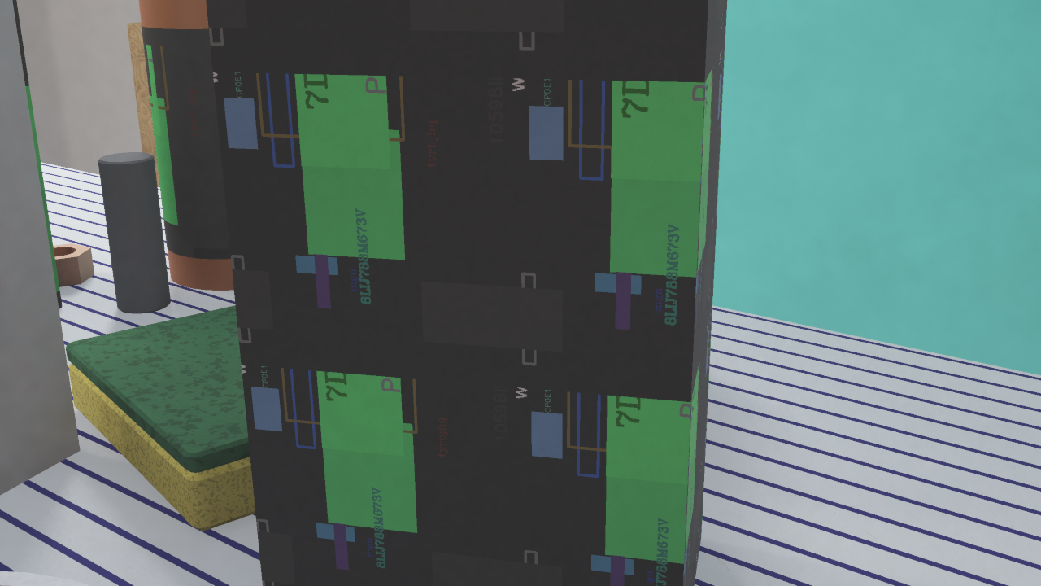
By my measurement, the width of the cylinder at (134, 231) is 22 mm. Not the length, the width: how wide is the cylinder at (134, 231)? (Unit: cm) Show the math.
Actual size ≈ 2.2 cm (as stated)
So the width is 2.2 cm.
